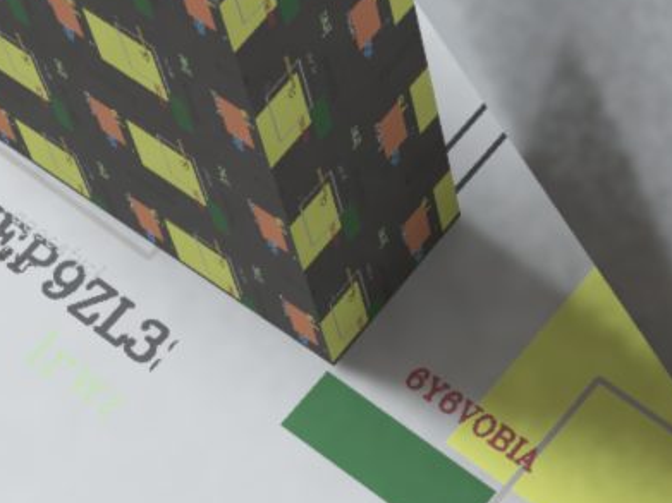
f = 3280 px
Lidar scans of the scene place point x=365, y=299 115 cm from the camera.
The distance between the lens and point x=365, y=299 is 115 cm.
